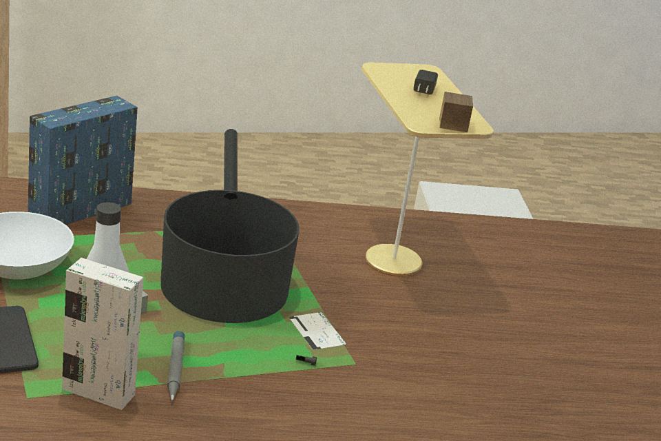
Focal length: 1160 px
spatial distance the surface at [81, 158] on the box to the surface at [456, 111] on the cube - 0.6m.
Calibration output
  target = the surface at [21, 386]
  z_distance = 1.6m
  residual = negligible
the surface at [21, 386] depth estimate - 1.6m.
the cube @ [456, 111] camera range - 1.78m.
